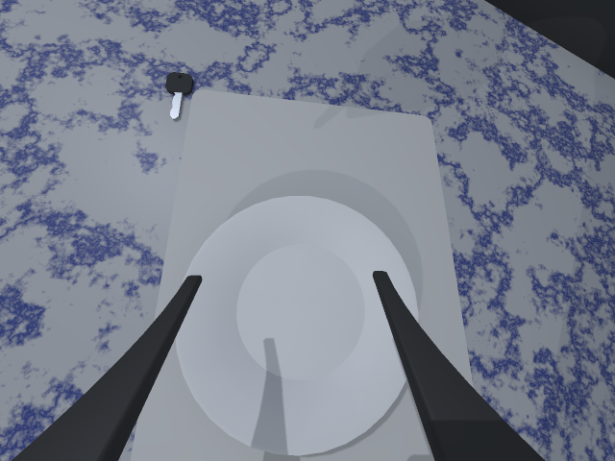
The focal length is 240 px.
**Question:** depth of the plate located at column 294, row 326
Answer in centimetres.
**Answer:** Roughly 19.5 cm

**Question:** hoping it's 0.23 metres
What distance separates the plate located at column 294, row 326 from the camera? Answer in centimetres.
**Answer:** Roughly 19.5 cm

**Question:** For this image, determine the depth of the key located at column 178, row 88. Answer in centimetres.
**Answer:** Roughly 23.9 cm

